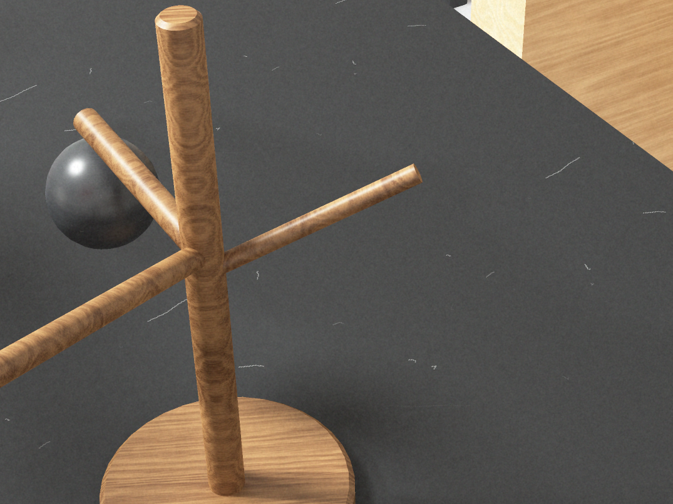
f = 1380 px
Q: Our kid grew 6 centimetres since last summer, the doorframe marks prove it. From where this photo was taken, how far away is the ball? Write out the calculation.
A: True size ≈ 5.3 cm
Endpoints: (53, 163), (124, 244)
Size in the image = √((124 − 53)² + (244 − 163)²) = 108 px
Distance = focal length × true size ÷ size in the image = 1380 × 5.3 ÷ 108 = 67.7 cm
